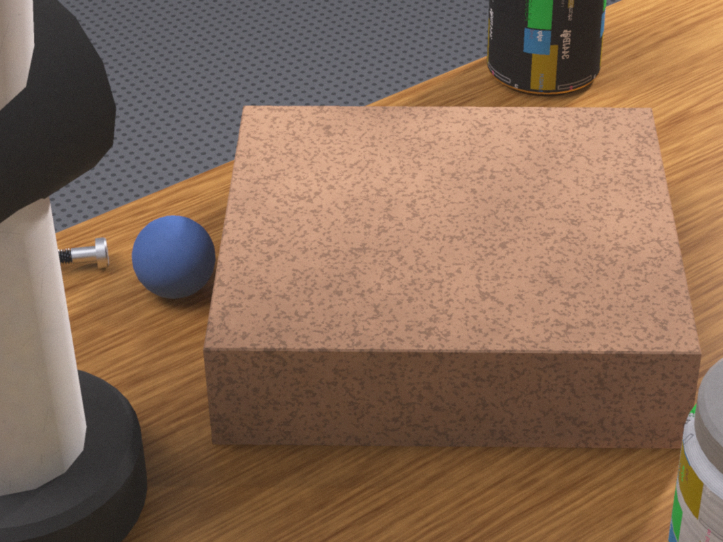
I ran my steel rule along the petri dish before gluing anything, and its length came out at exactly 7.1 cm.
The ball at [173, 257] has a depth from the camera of 76.7 cm.
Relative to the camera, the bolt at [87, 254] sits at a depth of 80.6 cm.
